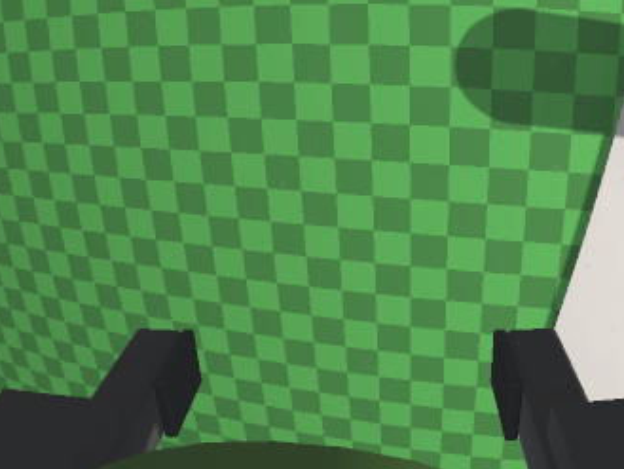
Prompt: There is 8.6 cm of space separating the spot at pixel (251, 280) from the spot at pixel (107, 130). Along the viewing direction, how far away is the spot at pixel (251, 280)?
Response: 26.7 cm

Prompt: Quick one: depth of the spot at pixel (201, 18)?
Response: 22.4 cm

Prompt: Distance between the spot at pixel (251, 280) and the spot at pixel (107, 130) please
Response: 8.6 cm

